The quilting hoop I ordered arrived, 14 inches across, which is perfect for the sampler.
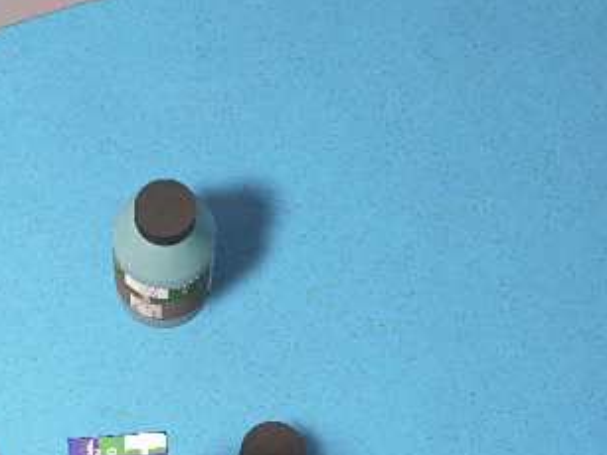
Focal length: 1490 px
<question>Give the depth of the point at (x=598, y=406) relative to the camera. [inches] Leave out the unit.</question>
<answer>32</answer>
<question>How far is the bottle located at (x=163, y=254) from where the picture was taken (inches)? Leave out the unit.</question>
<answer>28.5</answer>
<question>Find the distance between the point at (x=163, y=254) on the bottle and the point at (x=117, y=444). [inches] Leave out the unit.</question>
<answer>5.9</answer>
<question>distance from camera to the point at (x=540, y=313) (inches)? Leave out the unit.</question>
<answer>32.6</answer>
